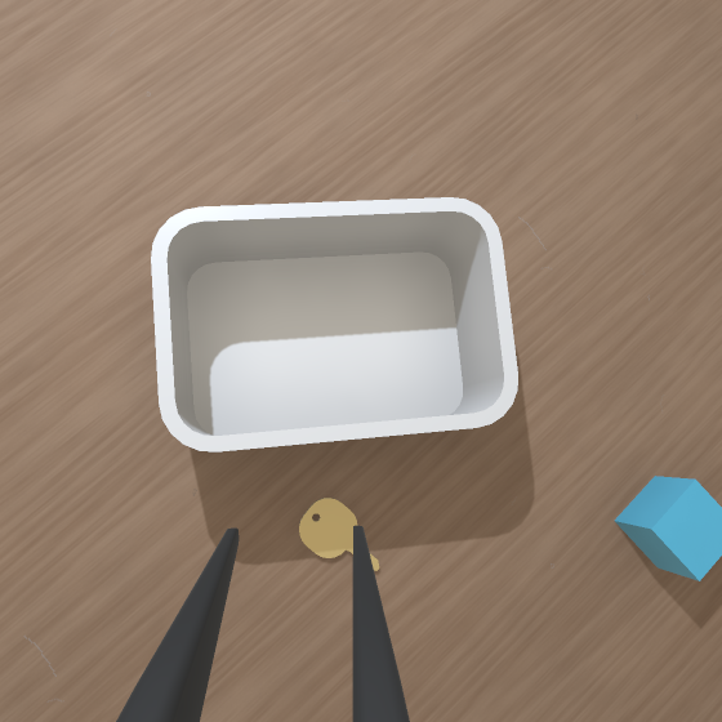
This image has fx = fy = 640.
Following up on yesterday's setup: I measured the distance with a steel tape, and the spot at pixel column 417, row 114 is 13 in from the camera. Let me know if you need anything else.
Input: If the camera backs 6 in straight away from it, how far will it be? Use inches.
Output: Going by the figure you gave, it's 19 in.
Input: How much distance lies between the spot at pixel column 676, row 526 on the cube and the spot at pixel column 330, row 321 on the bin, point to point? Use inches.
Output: Straight line: 7.2 in.
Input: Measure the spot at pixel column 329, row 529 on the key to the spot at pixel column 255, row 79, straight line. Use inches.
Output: It comes to 8.8 in.
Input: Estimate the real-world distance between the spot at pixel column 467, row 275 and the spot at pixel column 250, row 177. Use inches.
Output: I get 4.6 in.
